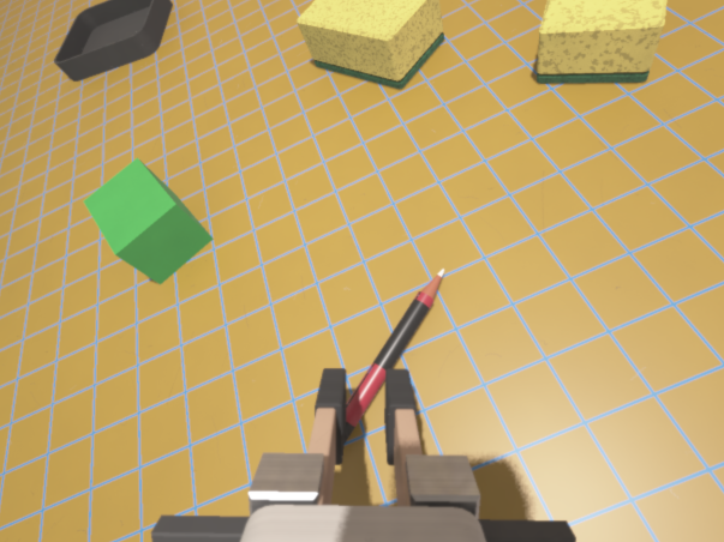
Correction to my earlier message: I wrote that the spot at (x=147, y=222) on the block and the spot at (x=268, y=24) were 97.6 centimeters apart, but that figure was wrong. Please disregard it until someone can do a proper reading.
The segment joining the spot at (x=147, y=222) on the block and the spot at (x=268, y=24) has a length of 25.1 centimeters.
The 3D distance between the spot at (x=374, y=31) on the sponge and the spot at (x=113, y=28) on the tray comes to 38.3 centimeters.
